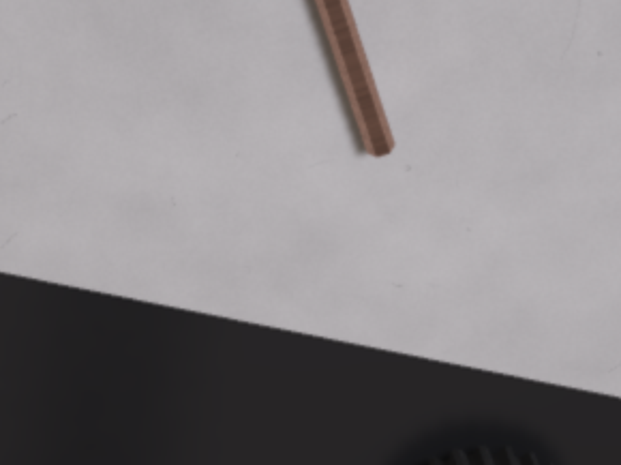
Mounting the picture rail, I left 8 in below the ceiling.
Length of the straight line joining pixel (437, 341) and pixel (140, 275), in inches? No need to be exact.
3 in

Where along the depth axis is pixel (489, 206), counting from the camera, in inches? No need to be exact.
12 in

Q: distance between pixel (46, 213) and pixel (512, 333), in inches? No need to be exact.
5 in

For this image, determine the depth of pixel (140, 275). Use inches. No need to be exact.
12 in

